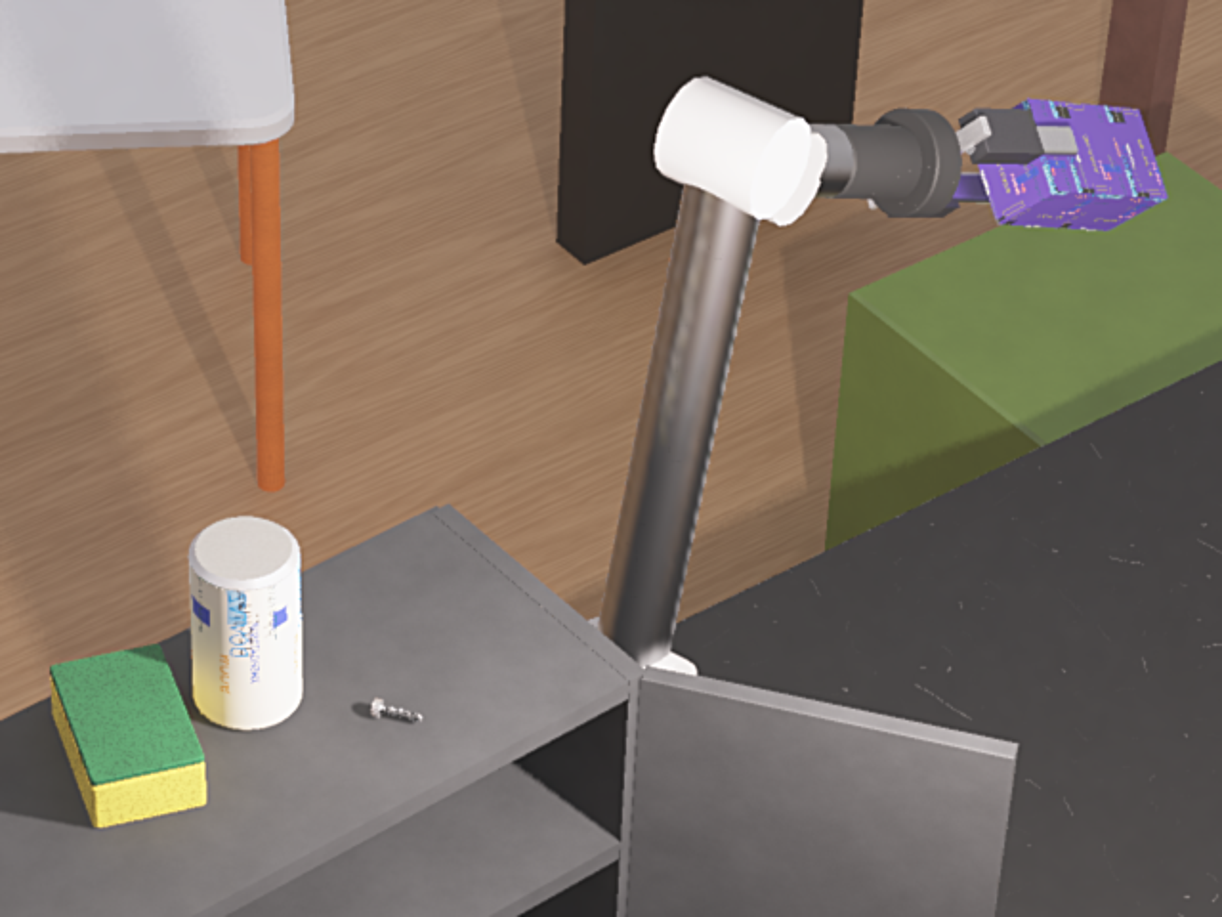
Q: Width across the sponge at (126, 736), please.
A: 0.08 meters
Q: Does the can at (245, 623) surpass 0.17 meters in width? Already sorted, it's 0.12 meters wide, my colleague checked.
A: no
